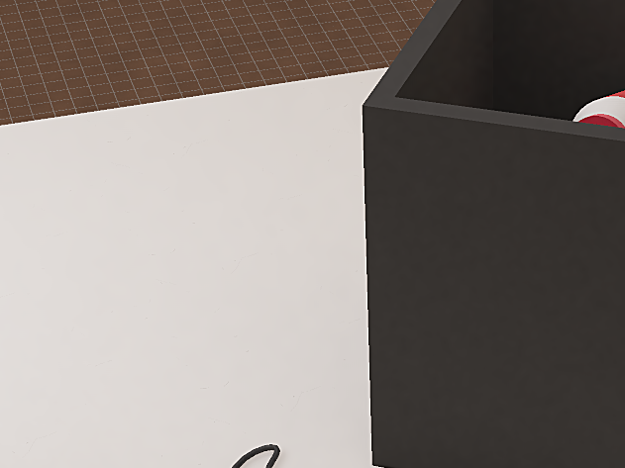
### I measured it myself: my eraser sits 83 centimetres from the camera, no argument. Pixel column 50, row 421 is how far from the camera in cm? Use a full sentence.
Seen from the camera, pixel column 50, row 421 lies at a depth of 134.9 centimetres.

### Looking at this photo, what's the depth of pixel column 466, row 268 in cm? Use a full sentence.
The depth of pixel column 466, row 268 is 121.8 centimetres.

